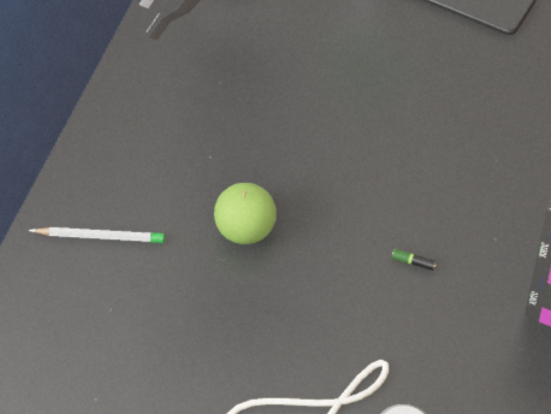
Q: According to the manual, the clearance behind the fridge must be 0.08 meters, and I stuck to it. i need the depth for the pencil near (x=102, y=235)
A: 1.91 meters from the camera.
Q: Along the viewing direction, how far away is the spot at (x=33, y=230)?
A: The depth is 1.92 meters.
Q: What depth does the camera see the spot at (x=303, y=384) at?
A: Depth: 1.82 meters.
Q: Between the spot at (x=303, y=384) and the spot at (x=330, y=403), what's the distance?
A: It's about 0.04 meters.
